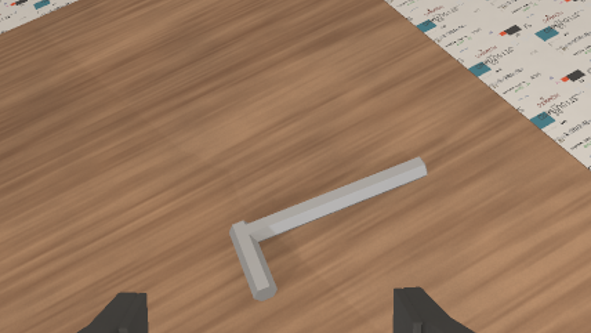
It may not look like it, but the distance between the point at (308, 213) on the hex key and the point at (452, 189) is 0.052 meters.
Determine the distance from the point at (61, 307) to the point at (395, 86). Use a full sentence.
As the crow flies, the point at (61, 307) to the point at (395, 86) is 0.154 meters.
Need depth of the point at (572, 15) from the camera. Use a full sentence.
Seen from the camera, the point at (572, 15) lies at a depth of 1.266 meters.
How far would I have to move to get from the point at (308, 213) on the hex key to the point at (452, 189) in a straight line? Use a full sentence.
The segment joining the point at (308, 213) on the hex key and the point at (452, 189) has a length of 0.052 meters.
